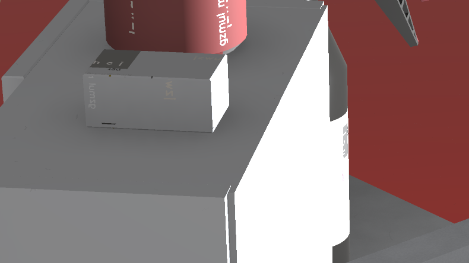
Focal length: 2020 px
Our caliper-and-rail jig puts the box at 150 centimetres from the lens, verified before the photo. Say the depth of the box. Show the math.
Distance = 150.0 cm (given)
So the depth is 150.0 cm.
